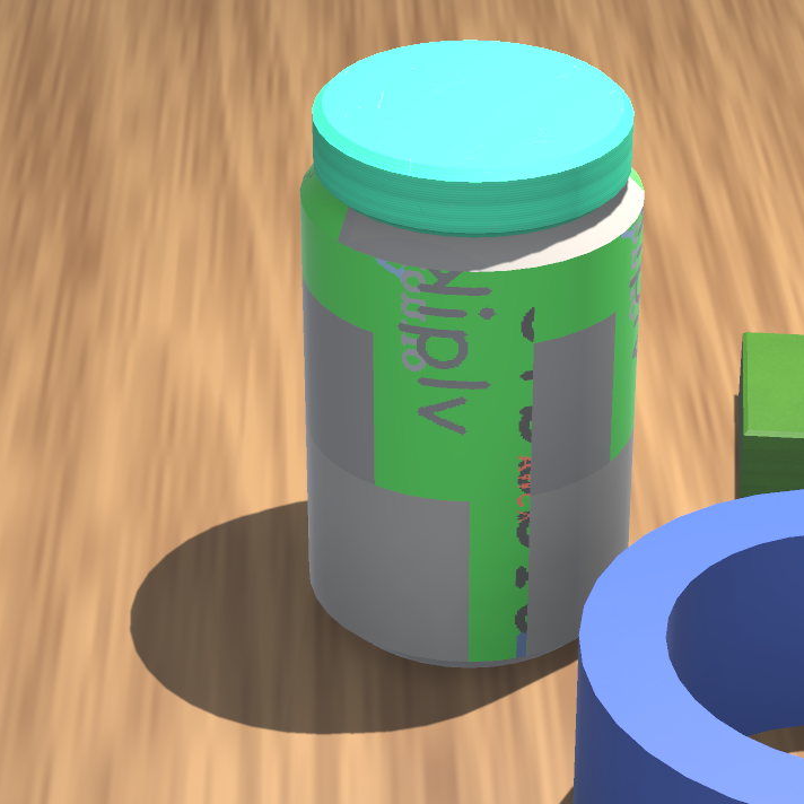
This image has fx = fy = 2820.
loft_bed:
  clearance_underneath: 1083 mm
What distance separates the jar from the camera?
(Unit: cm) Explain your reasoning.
Physical size ≈ 6.8 cm
Edge pixels: (304, 354), (636, 354)
Size in the image = 636 - 304 = 332 px
Distance from the camera = focal length · physical size / size in the image = 2820 · 6.8 / 332 = 57.8 cm
